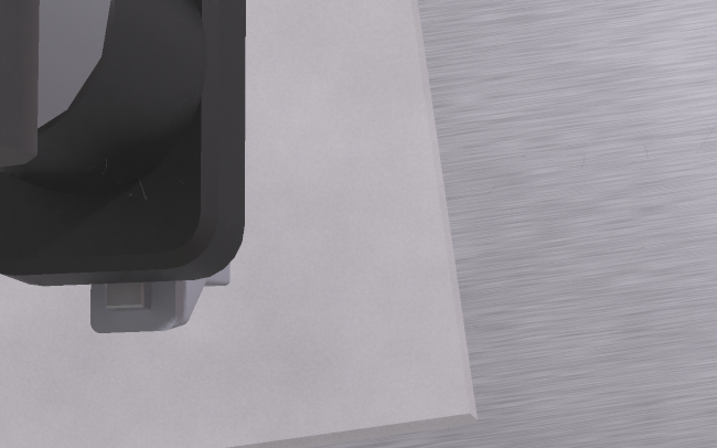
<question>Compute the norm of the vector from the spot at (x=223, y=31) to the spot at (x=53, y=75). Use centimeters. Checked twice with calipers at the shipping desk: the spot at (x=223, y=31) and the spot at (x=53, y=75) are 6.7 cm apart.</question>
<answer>6.7</answer>
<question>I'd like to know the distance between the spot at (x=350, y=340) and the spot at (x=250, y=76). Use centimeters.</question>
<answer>6</answer>
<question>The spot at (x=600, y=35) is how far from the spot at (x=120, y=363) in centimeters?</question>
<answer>71.3</answer>
